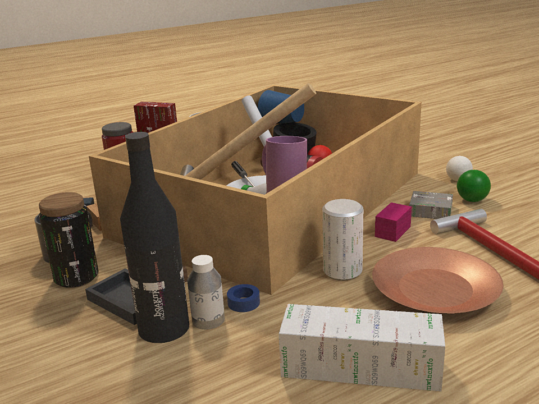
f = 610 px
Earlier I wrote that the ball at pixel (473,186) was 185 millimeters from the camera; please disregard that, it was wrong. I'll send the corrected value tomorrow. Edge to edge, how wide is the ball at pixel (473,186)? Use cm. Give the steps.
Distance ≈ 124.5 cm
Edge pixels: (457, 185), (490, 185)
Apparent span = 490 - 457 = 33 px
Real span = distance · apparent span / focal length = 124.5 · 33 / 610 = 6.7 cm
